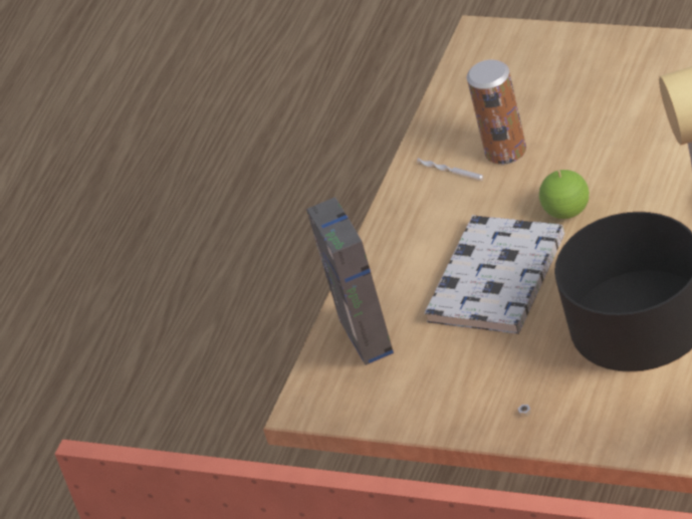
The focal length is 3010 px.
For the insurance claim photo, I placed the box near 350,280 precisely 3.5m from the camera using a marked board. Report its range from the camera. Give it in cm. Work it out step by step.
Depth ≈ 350.0 cm, as given
There's nothing to calculate: the depth is 350.0 cm.
